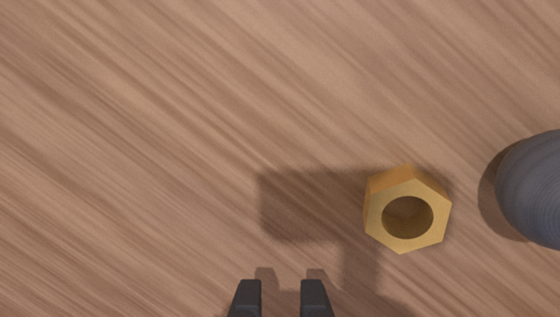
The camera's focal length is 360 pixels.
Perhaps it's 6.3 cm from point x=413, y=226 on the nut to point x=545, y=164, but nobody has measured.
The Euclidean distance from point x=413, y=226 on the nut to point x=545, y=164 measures 4.6 cm.
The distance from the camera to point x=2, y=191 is 15.8 cm.
